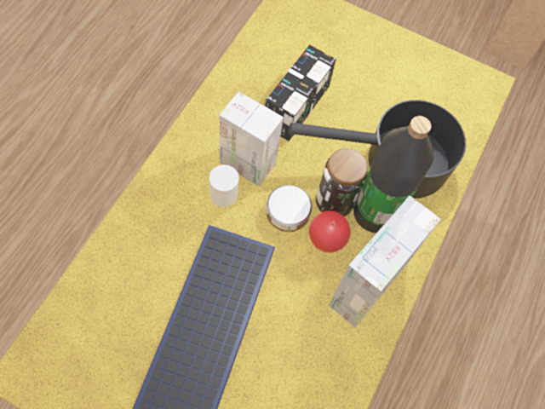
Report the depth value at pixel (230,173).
1178mm
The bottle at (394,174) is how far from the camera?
1022mm
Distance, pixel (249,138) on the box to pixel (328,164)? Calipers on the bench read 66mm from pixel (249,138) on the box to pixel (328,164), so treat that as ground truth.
66mm
